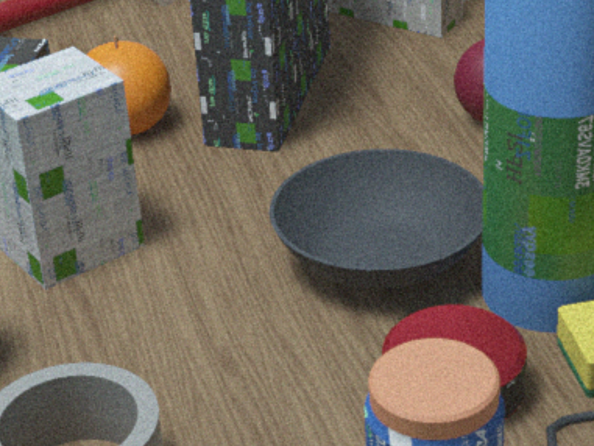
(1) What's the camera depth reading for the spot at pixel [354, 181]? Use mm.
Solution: 1104
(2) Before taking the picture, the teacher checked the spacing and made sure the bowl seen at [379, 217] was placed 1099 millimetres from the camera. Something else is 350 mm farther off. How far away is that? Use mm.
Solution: 1449
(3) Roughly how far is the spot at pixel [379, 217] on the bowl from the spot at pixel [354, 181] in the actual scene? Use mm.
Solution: 31
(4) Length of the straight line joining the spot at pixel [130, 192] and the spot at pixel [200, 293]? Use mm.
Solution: 85
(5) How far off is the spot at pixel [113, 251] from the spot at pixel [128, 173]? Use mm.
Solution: 57
